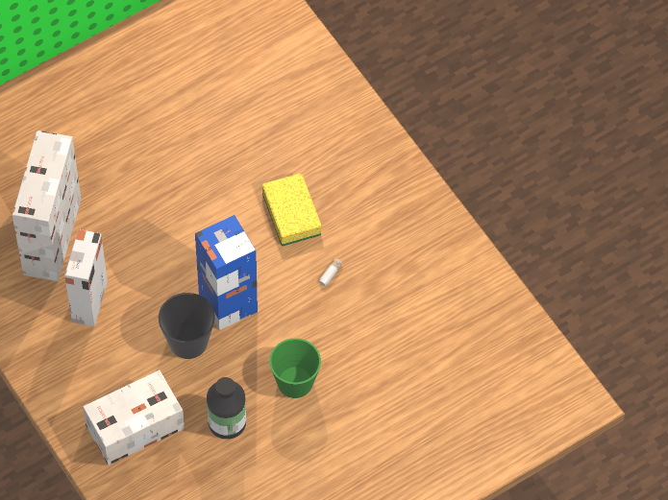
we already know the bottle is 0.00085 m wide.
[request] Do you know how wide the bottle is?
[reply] I think there's been a mix-up: it looks like 0.06 m, not 0.00085 m.
